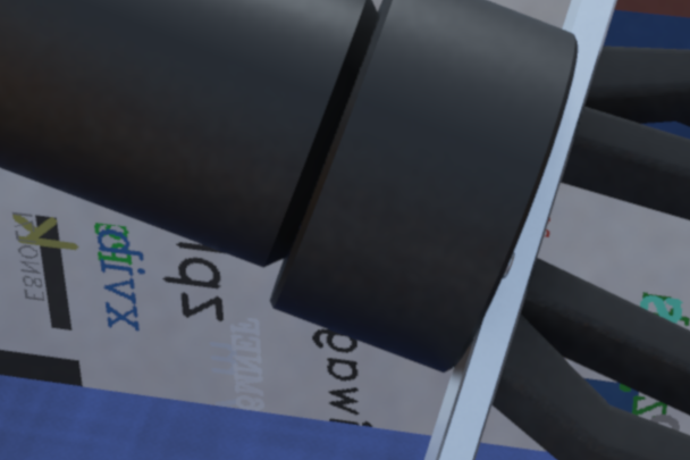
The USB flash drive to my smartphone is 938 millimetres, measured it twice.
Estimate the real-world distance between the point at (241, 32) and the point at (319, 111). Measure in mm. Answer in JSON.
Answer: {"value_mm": 18}
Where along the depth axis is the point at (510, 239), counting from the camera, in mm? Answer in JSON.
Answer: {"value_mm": 345}
